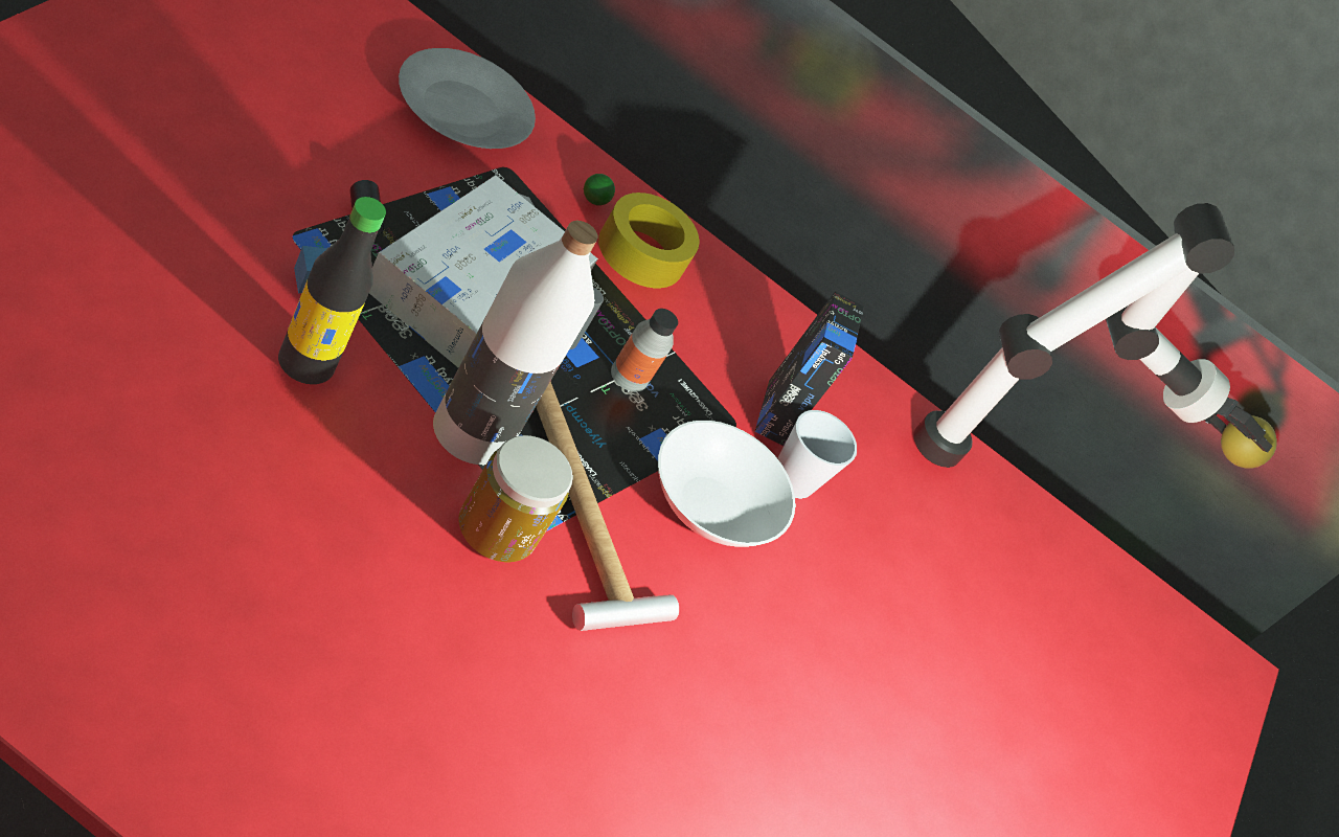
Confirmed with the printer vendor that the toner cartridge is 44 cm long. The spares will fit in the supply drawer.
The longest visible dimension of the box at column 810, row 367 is 19 cm.
